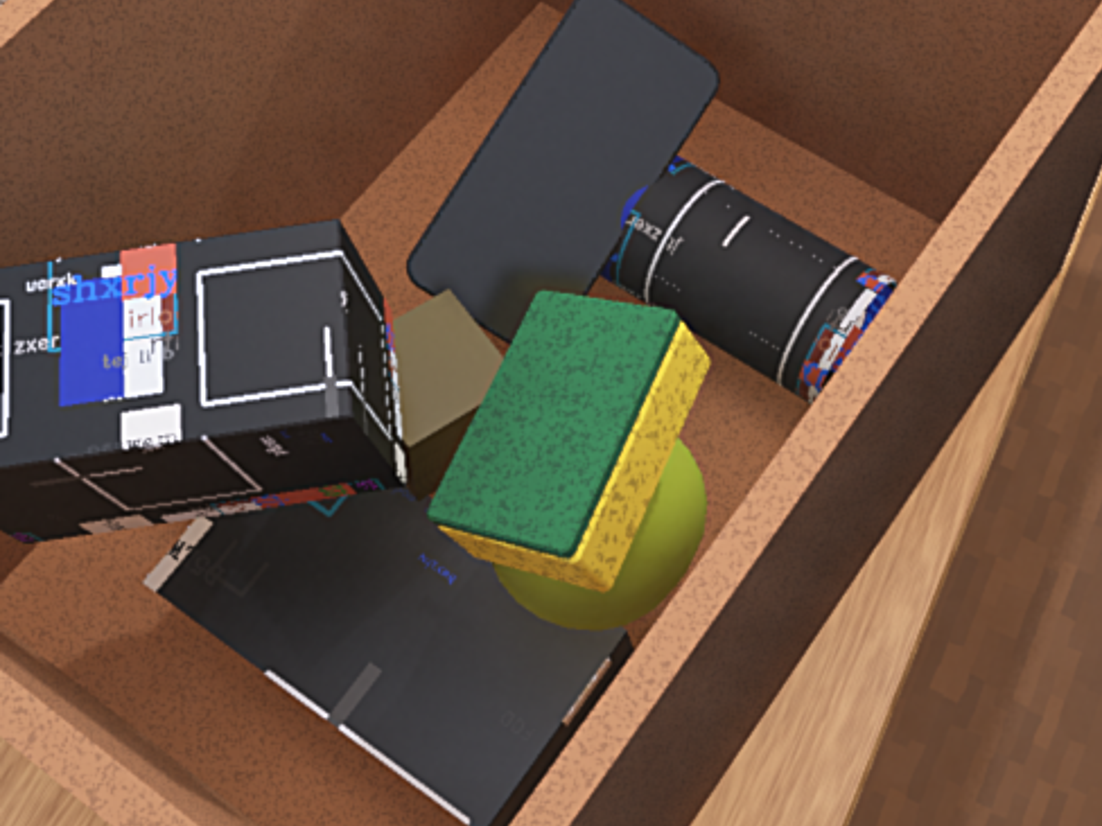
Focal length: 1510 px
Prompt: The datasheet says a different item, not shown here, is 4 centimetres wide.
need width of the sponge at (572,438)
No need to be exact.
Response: 6 centimetres.

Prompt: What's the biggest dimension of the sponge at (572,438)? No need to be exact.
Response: 9 centimetres.

